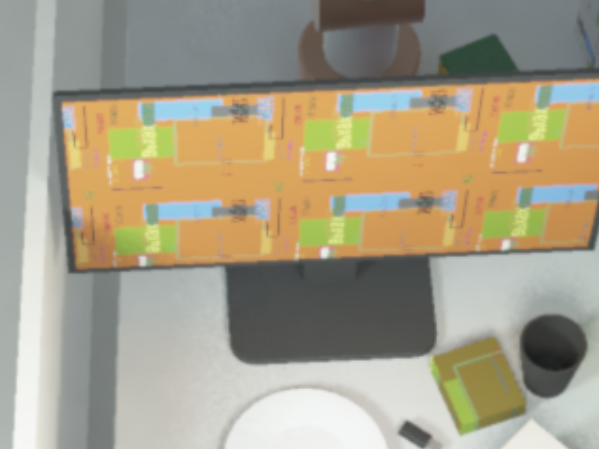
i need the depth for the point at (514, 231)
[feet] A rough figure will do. Somewhere near 10 ft.
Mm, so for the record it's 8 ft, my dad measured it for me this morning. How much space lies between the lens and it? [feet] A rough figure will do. 8 ft from the camera.
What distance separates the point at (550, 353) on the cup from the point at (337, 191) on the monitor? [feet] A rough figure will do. I get 1 ft.
